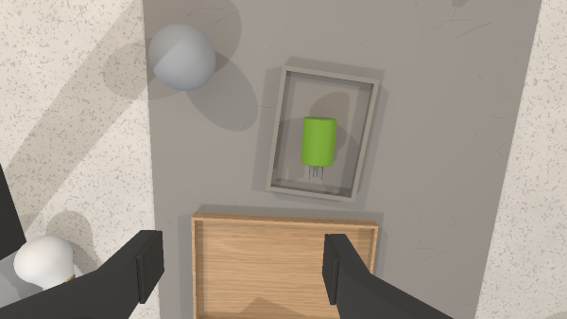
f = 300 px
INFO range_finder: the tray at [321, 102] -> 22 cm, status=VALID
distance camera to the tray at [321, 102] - 22 cm
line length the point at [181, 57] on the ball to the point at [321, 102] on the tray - 10 cm
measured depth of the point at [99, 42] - 22 cm
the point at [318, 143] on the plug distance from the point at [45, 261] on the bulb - 21 cm
